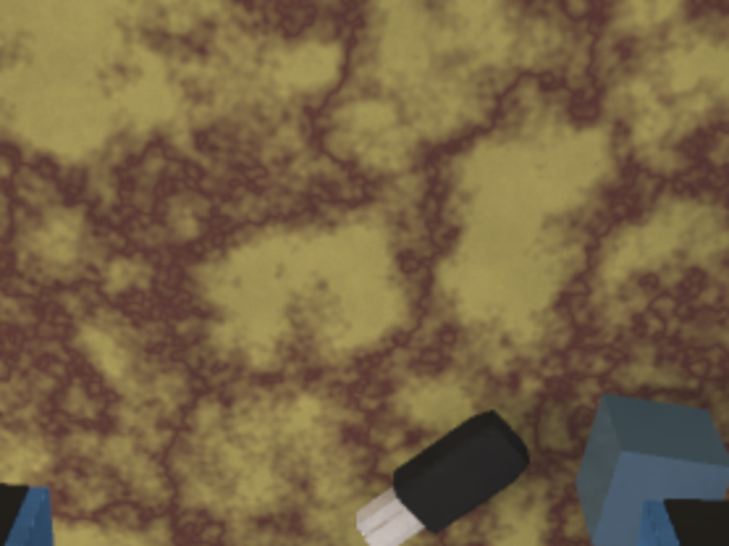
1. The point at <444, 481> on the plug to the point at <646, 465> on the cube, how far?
Approx. 51 mm.
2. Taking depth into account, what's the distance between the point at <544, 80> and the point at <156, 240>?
Approx. 98 mm.
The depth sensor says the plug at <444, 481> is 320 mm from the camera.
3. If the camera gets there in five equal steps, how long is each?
64 mm.
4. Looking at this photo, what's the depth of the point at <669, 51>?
Approx. 290 mm.
